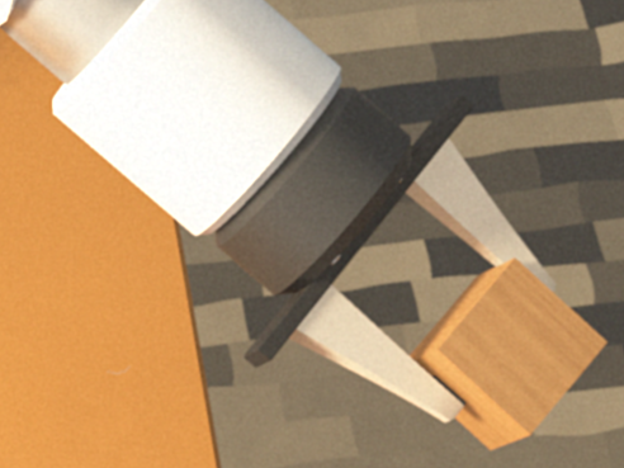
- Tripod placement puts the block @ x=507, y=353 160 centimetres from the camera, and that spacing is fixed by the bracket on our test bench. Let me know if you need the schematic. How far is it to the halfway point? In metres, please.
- 0.8 meters
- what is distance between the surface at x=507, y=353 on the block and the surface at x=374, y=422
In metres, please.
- About 1.09 meters
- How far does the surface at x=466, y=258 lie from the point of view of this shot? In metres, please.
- About 2.77 meters
